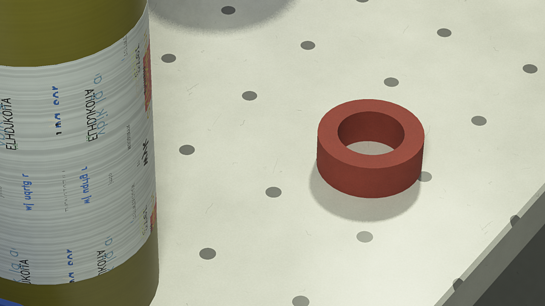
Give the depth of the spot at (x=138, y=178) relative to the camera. 0.733 m.
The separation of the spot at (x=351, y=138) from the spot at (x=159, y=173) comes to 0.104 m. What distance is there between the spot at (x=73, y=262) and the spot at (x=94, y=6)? 0.138 m.
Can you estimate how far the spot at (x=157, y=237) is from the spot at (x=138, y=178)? 0.064 m.
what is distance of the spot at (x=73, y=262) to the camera 0.803 m.
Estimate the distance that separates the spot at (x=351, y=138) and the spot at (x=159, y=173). 0.104 m.
